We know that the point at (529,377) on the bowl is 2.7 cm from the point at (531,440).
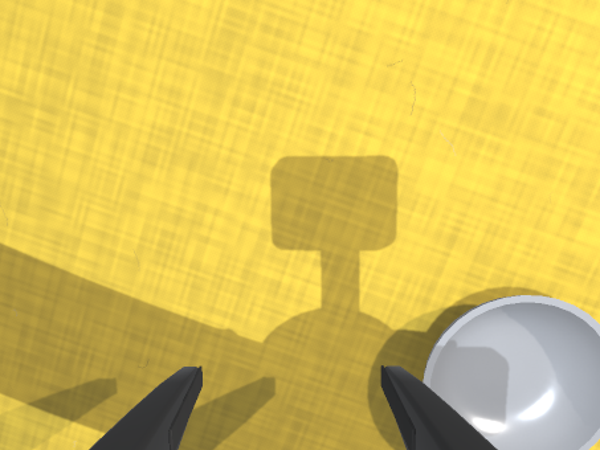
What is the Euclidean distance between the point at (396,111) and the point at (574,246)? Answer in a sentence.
I get 9.9 cm.
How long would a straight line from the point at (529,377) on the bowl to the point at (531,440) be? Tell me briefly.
2.7 cm
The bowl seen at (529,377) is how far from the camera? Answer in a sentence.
It's 18.9 cm away.
